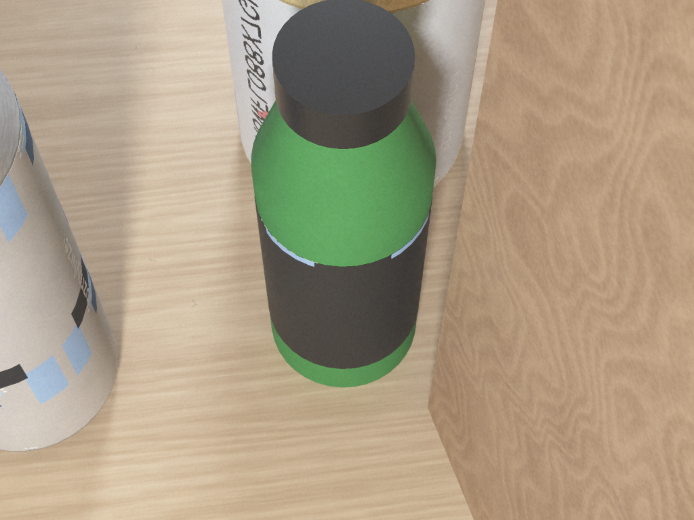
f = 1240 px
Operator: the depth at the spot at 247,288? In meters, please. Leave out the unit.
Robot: 0.386
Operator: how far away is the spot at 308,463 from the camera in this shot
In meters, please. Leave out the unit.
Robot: 0.36
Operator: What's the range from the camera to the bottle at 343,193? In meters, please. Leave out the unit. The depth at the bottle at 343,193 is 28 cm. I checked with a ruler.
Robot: 0.28
